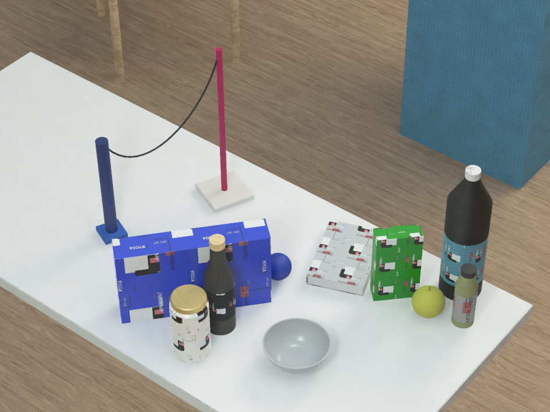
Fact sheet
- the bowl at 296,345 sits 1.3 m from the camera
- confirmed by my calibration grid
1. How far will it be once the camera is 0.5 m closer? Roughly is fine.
0.8 m.
